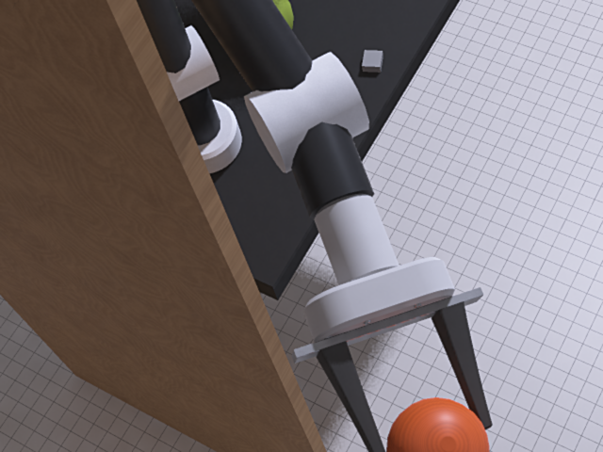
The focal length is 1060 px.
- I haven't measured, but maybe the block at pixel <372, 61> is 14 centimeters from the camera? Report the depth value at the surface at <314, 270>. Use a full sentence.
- The surface at <314, 270> has a depth from the camera of 195.5 centimeters.
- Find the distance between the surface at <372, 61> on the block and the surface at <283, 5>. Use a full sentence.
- The distance from the surface at <372, 61> on the block to the surface at <283, 5> is 11.5 centimeters.
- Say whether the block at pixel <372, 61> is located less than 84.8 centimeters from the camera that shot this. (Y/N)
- N
